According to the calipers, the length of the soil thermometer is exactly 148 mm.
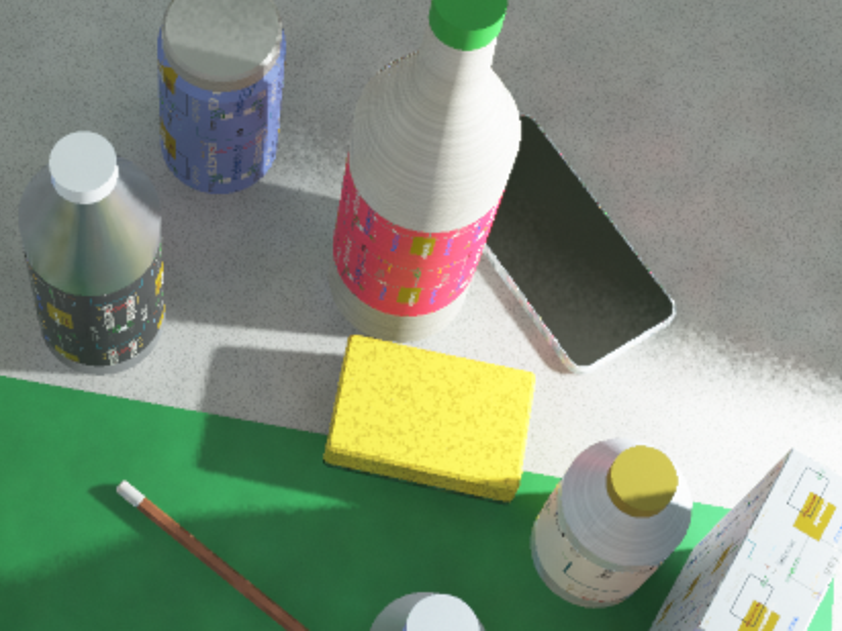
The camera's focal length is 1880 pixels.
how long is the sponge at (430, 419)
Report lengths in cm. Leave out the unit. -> 9.8
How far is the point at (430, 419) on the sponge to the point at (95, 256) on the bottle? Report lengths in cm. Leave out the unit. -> 20.6
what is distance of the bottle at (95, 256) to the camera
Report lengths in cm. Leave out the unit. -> 87
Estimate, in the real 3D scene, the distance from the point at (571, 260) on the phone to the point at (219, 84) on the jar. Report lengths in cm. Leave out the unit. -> 23.2
